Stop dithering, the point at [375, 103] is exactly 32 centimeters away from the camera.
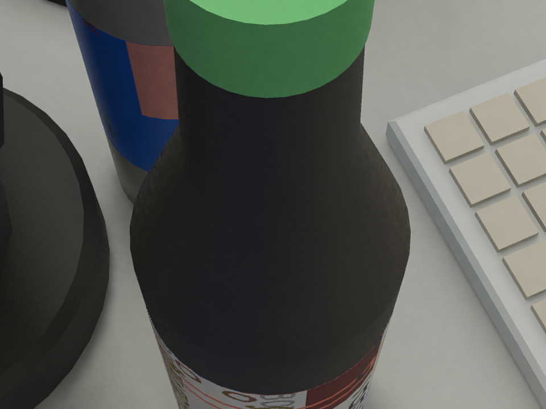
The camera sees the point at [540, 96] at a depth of 30.5 centimeters.
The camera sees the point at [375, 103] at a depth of 32 centimeters.
